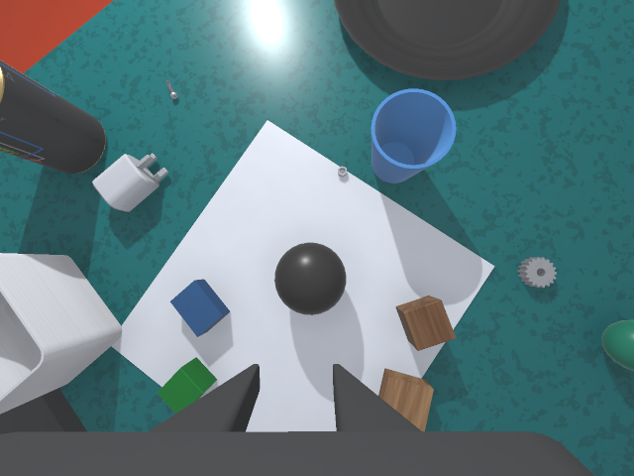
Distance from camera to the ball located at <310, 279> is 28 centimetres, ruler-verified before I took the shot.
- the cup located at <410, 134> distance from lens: 34 centimetres
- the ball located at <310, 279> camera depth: 28 centimetres
